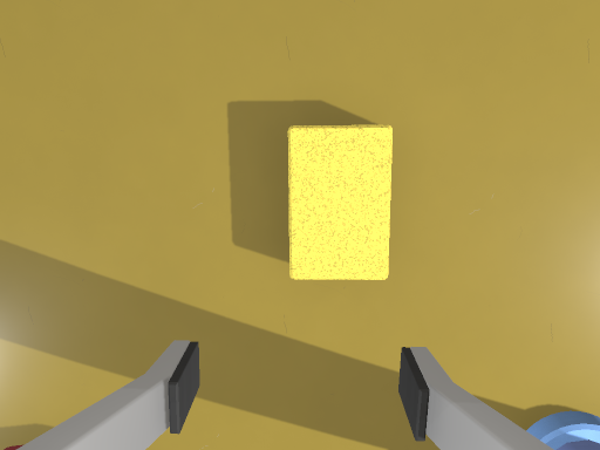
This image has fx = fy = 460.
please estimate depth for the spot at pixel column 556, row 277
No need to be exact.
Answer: 36cm
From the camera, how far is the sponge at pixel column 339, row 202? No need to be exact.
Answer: 31cm
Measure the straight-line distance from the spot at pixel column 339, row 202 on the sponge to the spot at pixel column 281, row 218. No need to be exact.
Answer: 6cm
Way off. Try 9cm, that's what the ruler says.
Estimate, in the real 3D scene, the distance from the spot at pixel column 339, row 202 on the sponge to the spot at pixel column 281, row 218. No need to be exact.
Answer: 9cm
